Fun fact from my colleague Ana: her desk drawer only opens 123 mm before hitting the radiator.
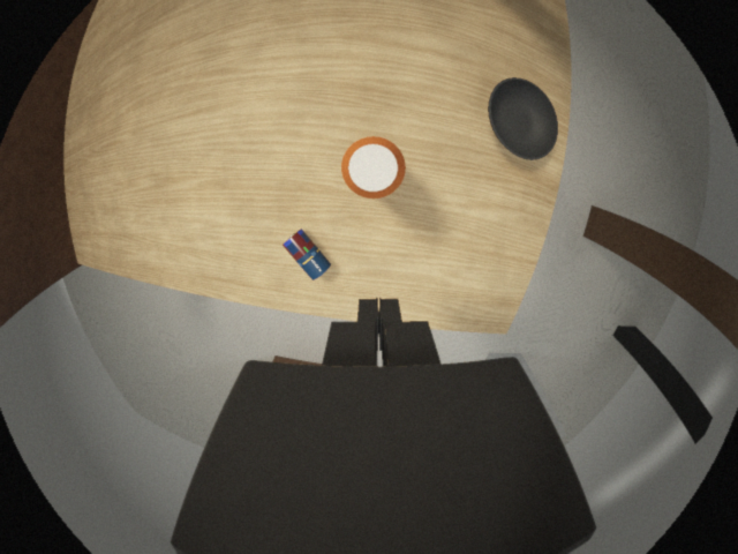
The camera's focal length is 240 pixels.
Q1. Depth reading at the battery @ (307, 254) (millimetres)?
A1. 288 mm

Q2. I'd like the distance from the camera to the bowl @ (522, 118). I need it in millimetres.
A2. 225 mm

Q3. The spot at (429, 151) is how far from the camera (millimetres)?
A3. 260 mm

